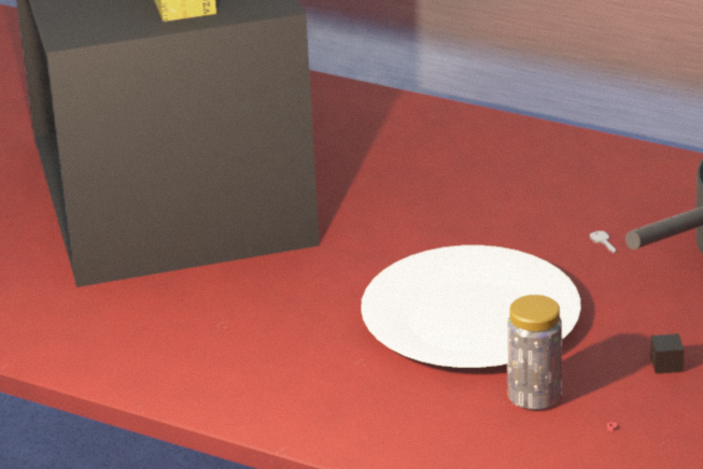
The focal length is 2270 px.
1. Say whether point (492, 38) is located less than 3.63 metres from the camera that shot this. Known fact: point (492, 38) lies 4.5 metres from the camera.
No
